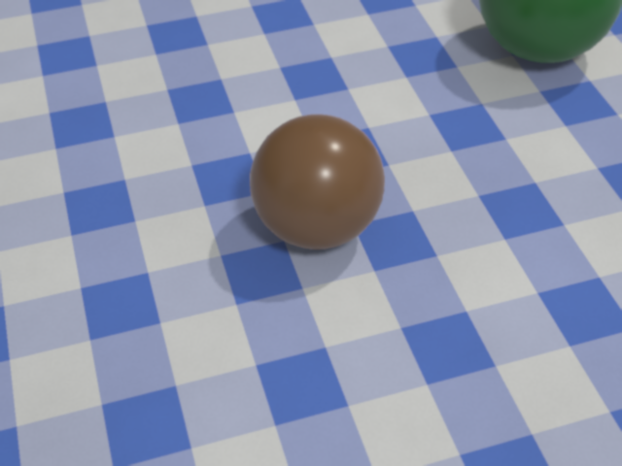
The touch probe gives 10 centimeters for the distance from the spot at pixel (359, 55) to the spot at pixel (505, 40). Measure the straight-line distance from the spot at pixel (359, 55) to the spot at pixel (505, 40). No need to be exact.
10 centimeters
